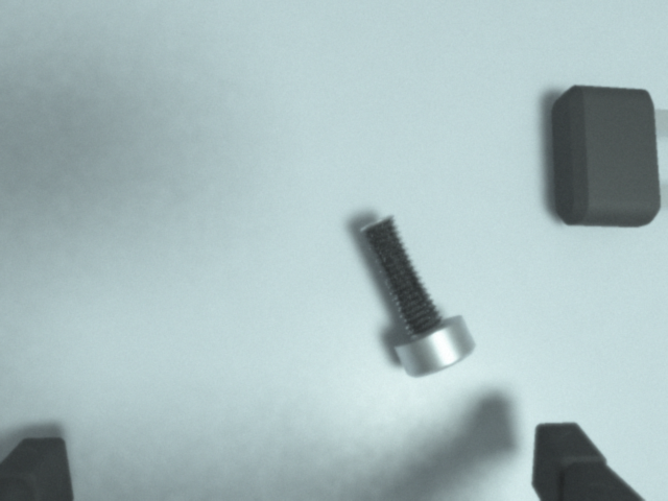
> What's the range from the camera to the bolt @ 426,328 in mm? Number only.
138
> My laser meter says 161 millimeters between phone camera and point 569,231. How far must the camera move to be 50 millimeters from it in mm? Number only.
111
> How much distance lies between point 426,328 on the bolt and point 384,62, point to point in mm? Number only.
77
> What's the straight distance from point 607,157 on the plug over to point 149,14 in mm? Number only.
130
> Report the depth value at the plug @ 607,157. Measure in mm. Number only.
149
